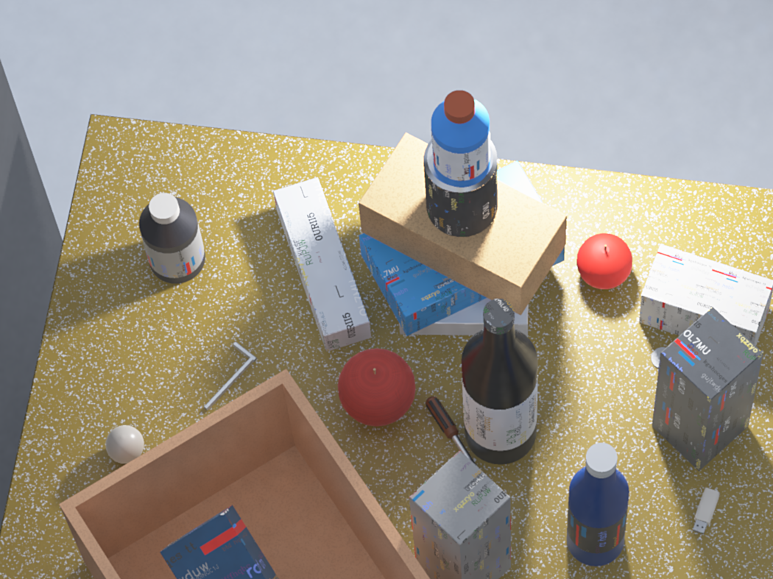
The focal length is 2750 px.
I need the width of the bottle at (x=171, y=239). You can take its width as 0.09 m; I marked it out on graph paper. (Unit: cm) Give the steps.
Actual size = 9.0 cm (from the question)
No estimate is needed, so the answer is 9.0 cm.
